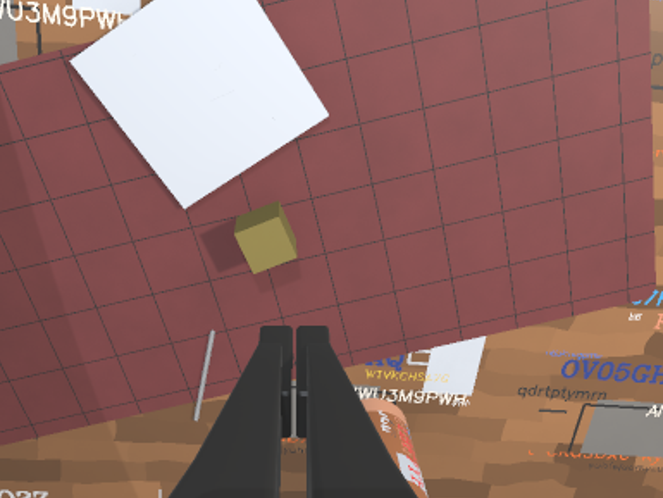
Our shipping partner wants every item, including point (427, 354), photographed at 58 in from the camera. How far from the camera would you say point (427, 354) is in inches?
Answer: 18.6 in
